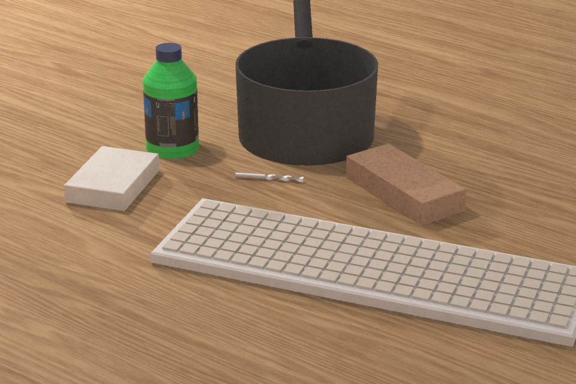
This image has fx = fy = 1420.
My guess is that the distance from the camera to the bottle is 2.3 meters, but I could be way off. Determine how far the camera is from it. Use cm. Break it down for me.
Physical size ≈ 13.6 cm
Opposite edges: (168, 42), (172, 158)
Size in the image = √((172 − 168)² + (158 − 42)²) = 116 px
Distance = focal length × physical size / size in the image = 1420 × 13.6 / 116 = 166.5 cm
